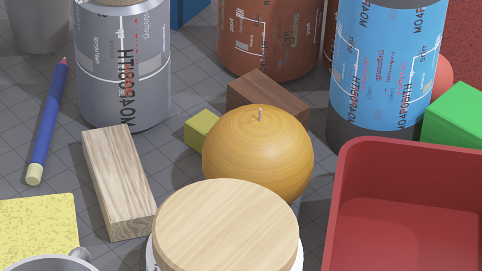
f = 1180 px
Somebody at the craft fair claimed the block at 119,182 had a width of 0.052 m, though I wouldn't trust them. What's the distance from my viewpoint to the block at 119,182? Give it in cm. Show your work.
Physical size: about 3.8 cm
Endpoints: (94, 189), (144, 174)
Size in pixels = sqrt((144 - 94)^2 + (189 - 174)^2) = 52 px
Distance from the camera = focal length * physical size / size in pixels = 1180 * 3.8 / 52 = 86.2 cm
